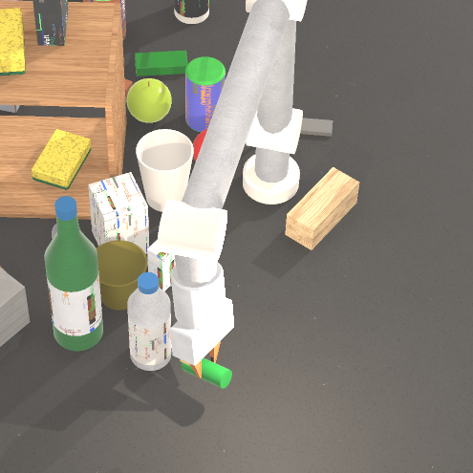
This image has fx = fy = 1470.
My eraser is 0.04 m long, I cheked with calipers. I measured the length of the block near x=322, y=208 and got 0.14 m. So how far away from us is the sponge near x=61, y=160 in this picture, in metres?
2.47 m
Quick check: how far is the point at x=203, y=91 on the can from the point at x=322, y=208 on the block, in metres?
0.29 m
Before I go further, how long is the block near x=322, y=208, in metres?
0.14 m
